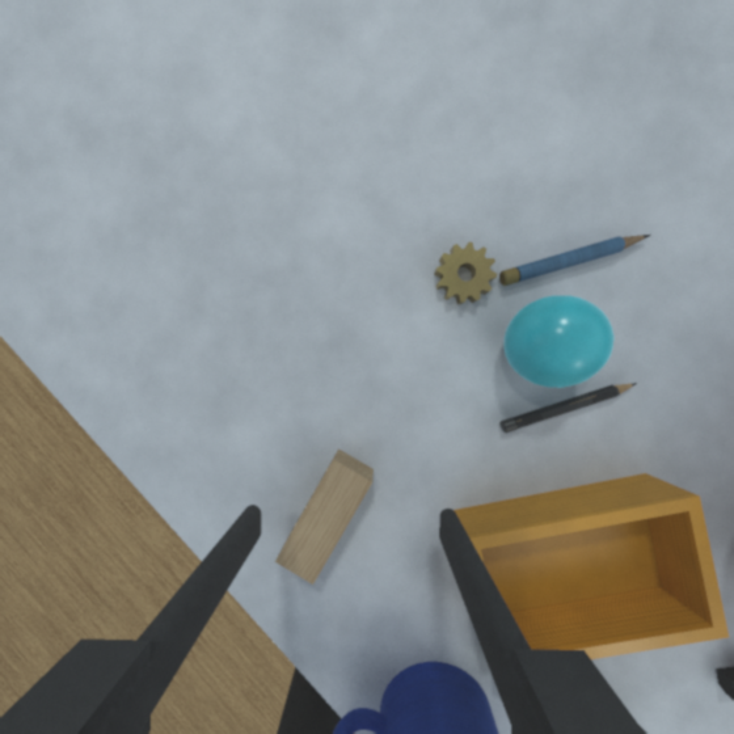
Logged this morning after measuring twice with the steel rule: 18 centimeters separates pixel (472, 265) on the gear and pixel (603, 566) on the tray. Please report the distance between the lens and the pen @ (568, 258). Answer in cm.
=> ~15 centimeters
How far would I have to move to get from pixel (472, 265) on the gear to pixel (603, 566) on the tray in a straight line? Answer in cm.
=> 18 centimeters
